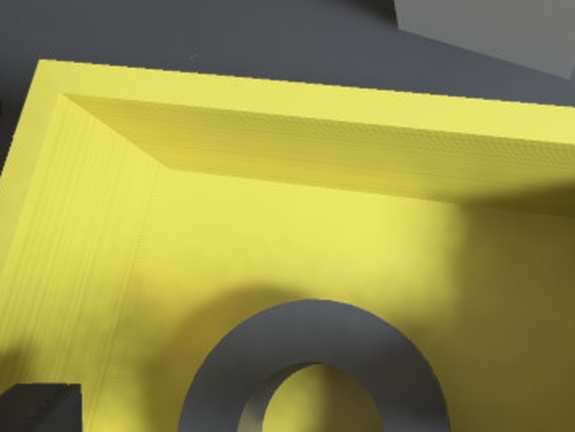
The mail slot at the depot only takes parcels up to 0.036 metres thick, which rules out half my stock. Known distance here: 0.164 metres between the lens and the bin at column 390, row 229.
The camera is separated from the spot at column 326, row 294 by 0.165 metres.
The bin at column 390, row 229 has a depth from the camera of 0.164 metres.
